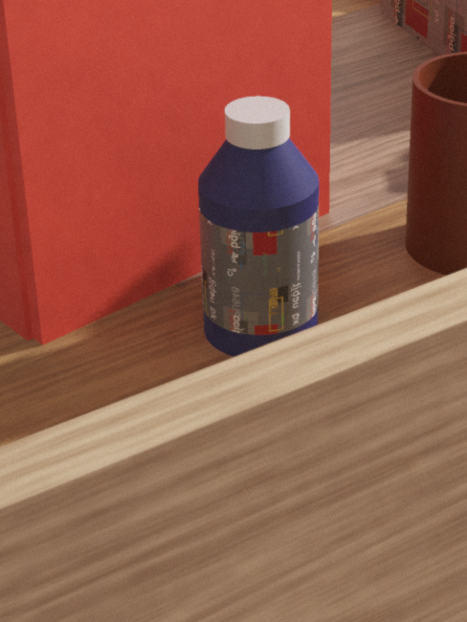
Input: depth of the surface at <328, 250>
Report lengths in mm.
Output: 764
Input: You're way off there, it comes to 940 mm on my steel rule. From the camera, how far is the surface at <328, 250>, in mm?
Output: 940
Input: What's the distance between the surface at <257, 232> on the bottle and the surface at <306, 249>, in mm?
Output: 37
